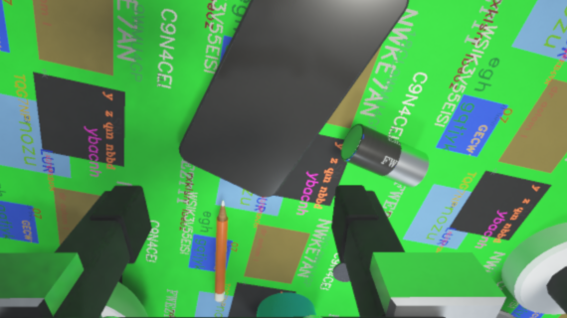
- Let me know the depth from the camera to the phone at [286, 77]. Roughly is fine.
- ~8 in.
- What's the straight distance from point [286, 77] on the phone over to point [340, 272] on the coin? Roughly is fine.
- ~7 in.
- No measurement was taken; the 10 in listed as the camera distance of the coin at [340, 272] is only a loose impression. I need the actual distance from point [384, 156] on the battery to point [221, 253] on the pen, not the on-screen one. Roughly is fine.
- ~6 in.
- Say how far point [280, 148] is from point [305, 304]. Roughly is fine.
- ~6 in.
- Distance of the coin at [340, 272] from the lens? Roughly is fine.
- ~11 in.
